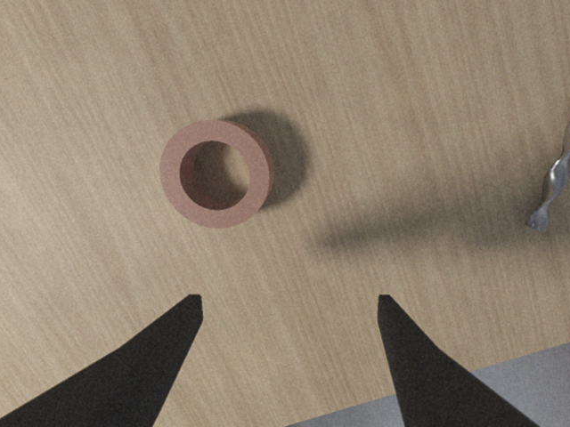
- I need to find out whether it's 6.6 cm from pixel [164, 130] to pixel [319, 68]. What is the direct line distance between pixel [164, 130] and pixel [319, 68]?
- About 8.1 cm.
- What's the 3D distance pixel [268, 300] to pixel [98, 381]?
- They're about 11.4 cm apart.
